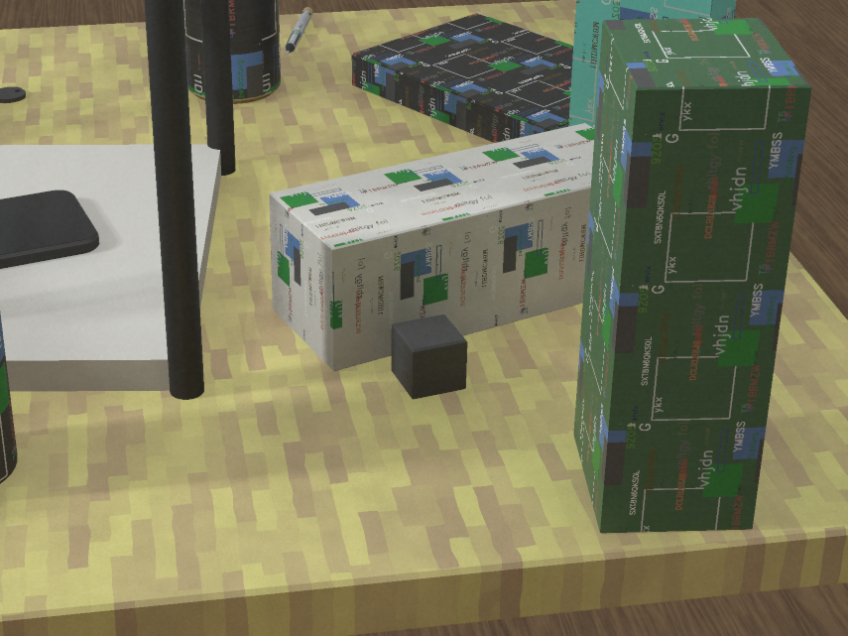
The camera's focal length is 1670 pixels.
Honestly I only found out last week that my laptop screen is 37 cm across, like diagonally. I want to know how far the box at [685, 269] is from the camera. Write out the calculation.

Physical size ≈ 21.8 cm
Edges: (673, 531), (709, 19)
Size in pixels = √((709 − 673)² + (531 − 19)²) = 513 px
Depth = focal length × physical size ÷ size in pixels = 1670 × 21.8 ÷ 513 = 71.0 cm
